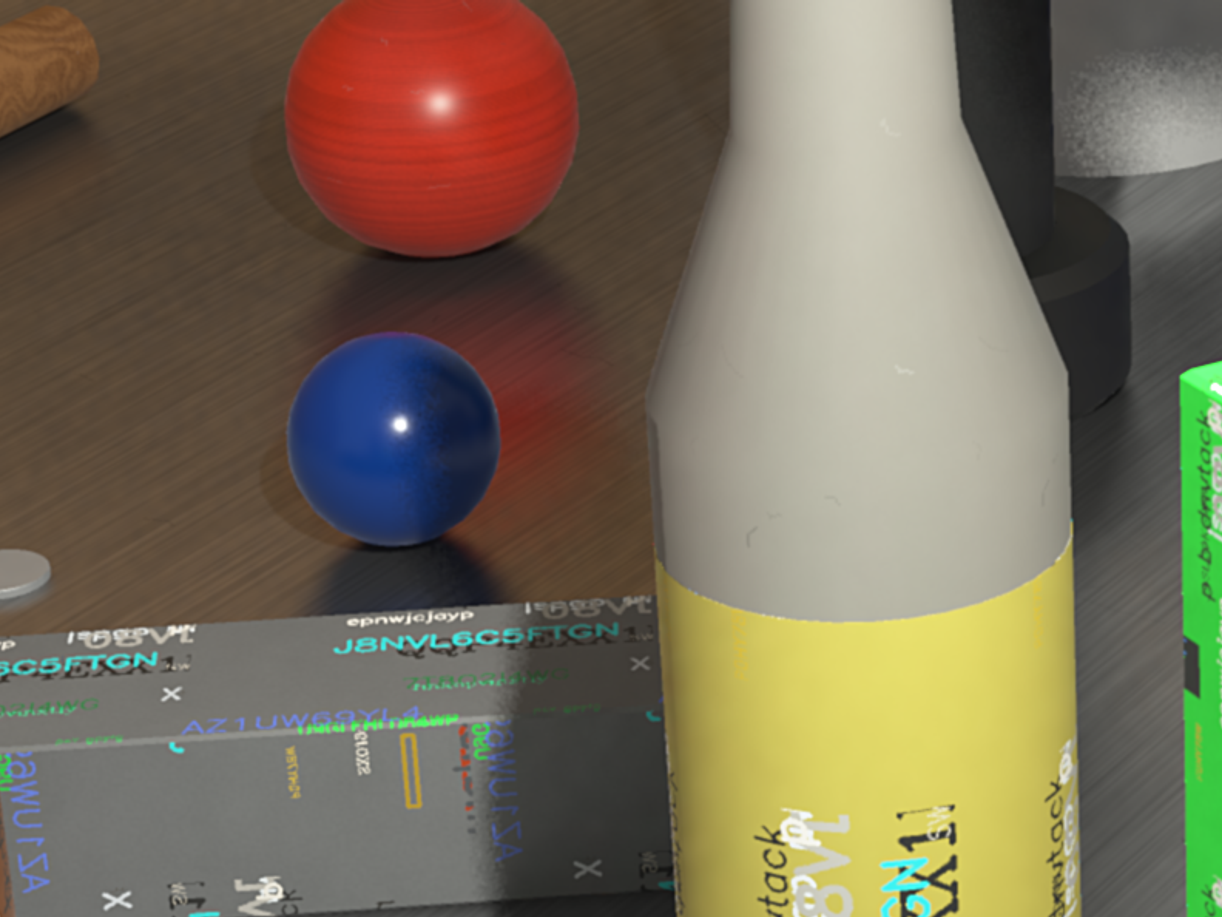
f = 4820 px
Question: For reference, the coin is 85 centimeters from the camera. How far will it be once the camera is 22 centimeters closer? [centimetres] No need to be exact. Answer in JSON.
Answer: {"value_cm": 63}

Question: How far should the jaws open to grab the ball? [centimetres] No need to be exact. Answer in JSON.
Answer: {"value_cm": 4}

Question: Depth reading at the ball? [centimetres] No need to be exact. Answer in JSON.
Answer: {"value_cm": 84}

